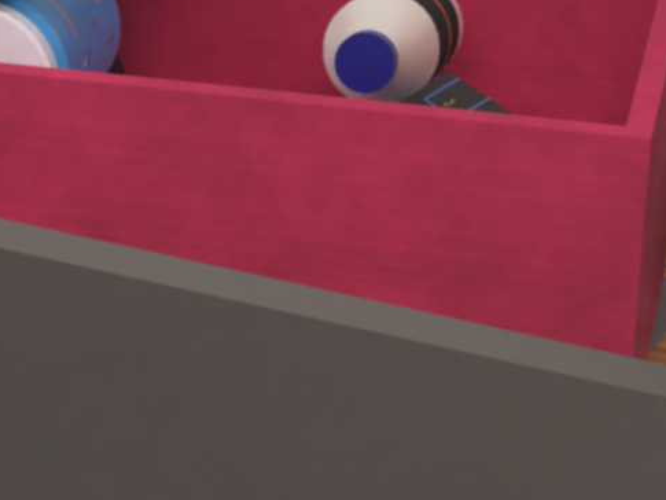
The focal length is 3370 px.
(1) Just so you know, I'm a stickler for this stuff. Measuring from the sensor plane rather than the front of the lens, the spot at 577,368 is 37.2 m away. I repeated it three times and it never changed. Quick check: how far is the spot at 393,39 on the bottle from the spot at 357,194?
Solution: They're about 6.5 inches apart.
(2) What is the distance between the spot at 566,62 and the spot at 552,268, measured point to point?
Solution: About 15.4 inches apart.
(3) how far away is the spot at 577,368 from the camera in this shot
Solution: 37.2 m can't be right. It looks like about 37.2 inches.
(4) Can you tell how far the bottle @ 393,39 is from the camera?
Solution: The depth is 65.7 inches.
